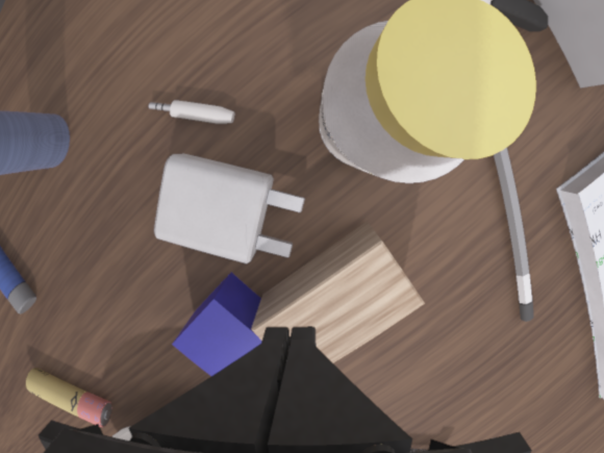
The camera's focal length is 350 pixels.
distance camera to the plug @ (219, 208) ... 5.8 inches
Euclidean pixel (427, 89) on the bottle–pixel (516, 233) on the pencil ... 5.9 inches
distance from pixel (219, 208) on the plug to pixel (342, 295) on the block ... 2.5 inches
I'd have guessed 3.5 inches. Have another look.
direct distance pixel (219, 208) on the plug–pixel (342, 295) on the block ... 2.5 inches
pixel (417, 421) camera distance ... 7.9 inches
